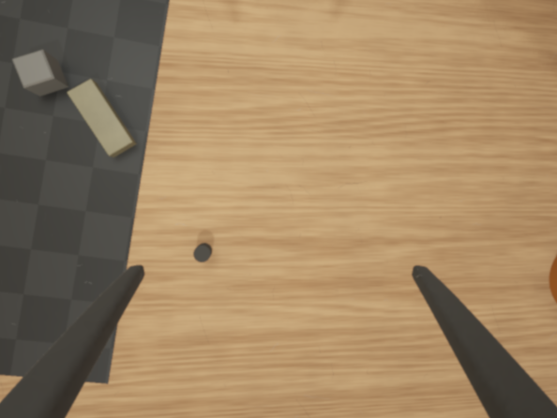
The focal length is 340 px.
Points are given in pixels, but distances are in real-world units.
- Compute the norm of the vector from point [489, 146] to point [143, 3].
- Straight line: 414 millimetres.
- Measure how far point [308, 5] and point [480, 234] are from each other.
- Approximately 327 millimetres.
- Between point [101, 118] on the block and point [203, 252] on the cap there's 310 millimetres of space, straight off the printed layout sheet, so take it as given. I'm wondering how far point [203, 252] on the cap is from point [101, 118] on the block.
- From what you told me, 310 millimetres.
